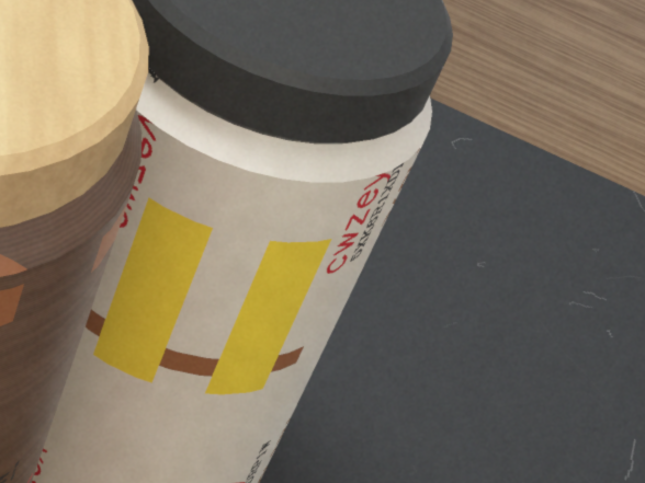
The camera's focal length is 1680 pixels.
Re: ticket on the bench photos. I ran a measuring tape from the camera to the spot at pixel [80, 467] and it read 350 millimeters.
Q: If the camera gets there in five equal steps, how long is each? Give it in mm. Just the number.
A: 70
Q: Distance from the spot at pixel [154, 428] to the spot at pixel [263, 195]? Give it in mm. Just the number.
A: 66
